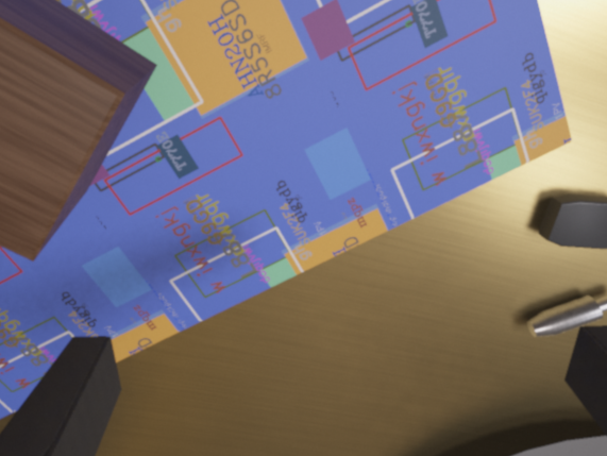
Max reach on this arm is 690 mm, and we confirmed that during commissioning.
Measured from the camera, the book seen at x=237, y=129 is 143 mm away.
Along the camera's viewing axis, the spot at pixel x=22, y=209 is 99 mm out.
